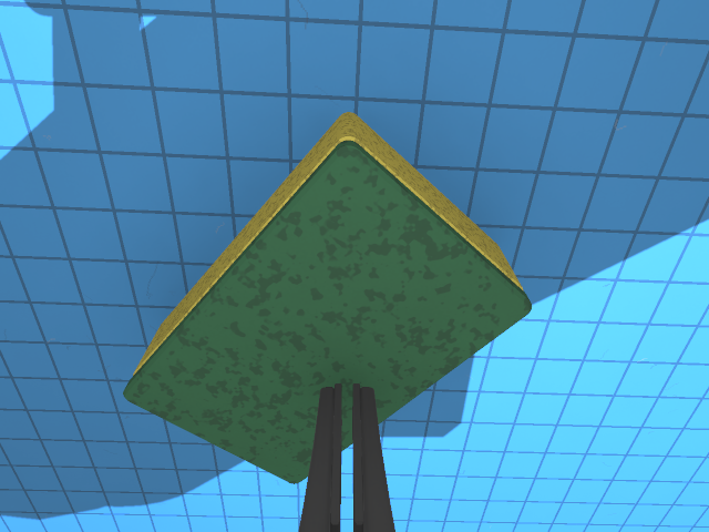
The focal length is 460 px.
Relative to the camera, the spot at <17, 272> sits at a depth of 152mm.
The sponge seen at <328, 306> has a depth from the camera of 119mm.
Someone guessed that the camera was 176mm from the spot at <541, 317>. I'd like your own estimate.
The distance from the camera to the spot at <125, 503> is 219mm.
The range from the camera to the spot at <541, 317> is 163mm.
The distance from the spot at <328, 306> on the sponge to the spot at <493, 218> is 61mm.
